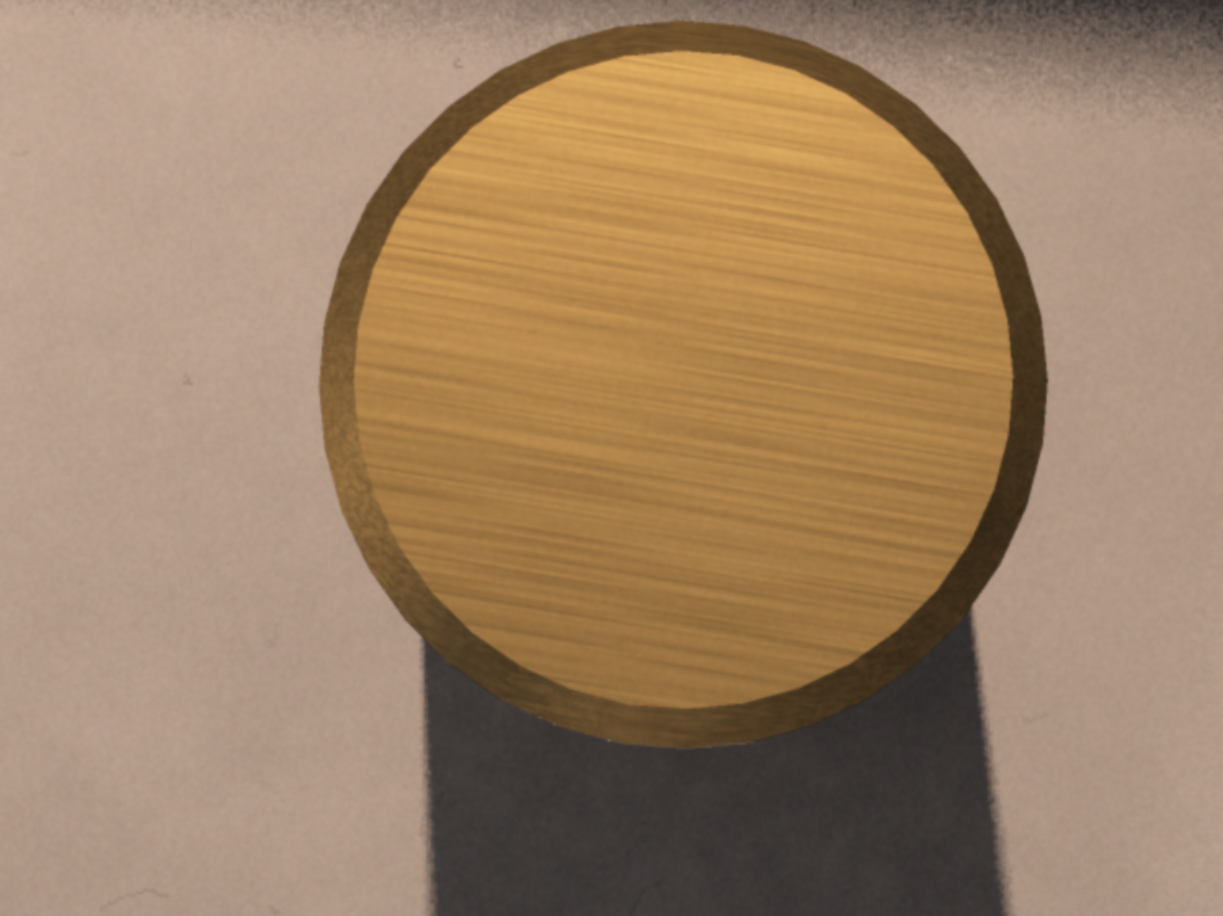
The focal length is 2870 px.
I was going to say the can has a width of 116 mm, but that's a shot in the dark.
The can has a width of 73 mm.
